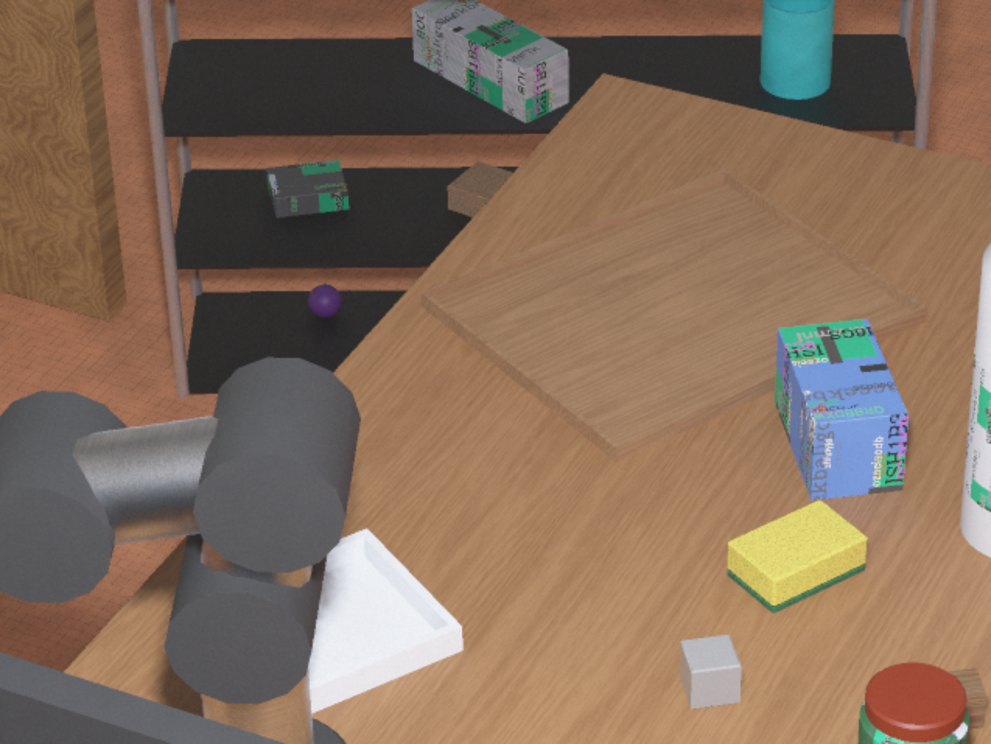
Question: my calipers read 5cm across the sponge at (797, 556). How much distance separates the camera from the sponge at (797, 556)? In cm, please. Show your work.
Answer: Physical size = 5.0 cm (from the question)
Edges: (779, 518), (813, 593)
Size in pixels = √((813 - 779)² + (593 - 518)²) = 82 px
Focal length ≈ 3280 px
Depth = focal length × physical size / size in pixels = 3280 × 5.0 / 82 = 200.0 cm
